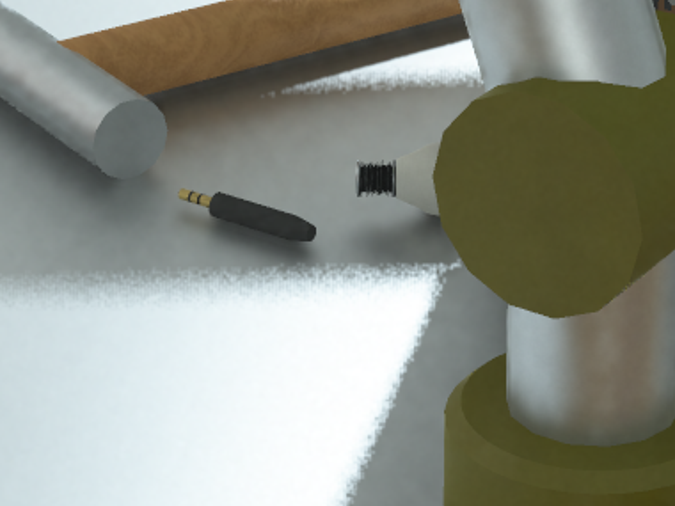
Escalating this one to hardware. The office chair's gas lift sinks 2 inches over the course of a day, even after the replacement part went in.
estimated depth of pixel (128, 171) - 35 inches
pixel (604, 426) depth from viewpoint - 27 inches
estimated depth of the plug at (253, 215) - 34 inches
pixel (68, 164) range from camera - 36 inches
